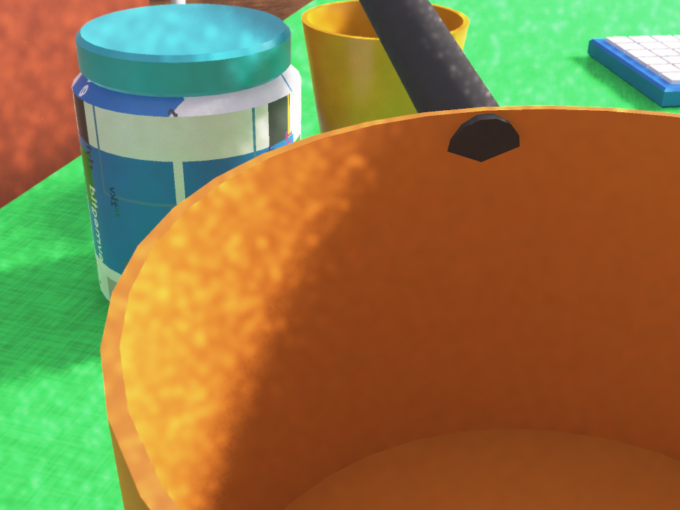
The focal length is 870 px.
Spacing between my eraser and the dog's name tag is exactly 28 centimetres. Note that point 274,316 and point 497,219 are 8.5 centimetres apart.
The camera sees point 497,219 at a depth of 29.5 centimetres.
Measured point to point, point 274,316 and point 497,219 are 8.5 centimetres apart.
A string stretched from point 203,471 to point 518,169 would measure 13.8 centimetres.
